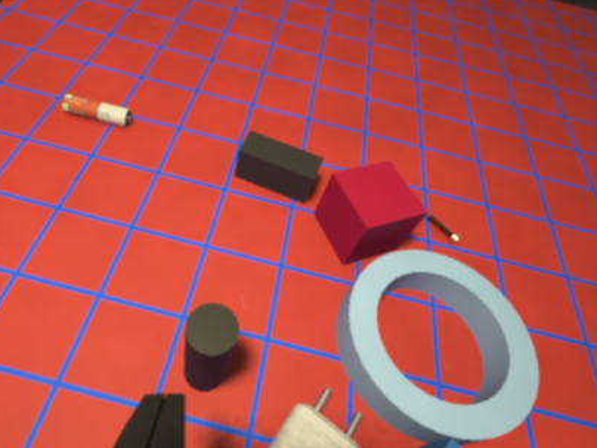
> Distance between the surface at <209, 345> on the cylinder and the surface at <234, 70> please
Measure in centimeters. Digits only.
29.2
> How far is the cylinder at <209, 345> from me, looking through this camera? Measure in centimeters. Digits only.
16.4
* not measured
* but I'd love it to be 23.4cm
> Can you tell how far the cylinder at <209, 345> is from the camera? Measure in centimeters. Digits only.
16.4
